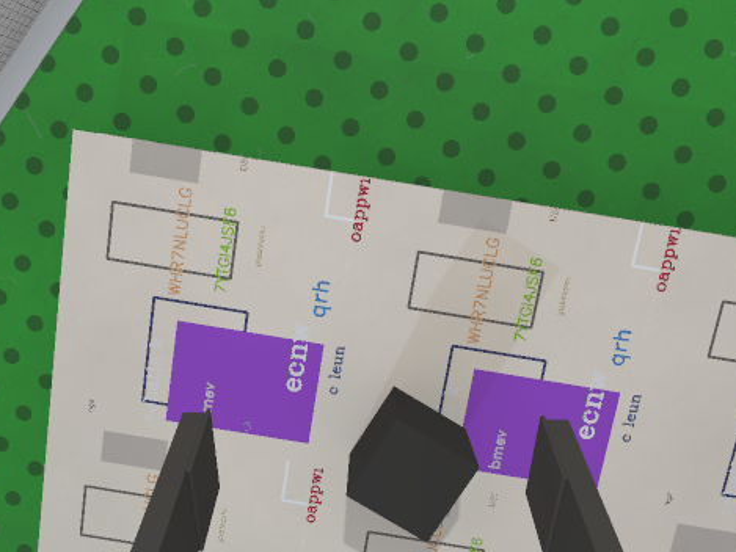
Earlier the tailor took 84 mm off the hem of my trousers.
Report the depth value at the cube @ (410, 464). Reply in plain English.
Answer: The range from the camera to the cube @ (410, 464) is 158 mm.
